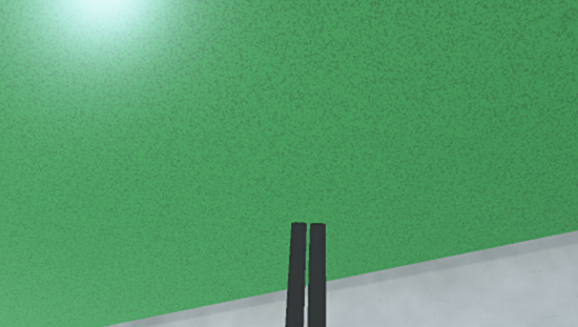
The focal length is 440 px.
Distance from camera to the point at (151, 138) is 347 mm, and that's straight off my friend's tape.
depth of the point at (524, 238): 414 mm.
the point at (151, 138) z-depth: 347 mm.
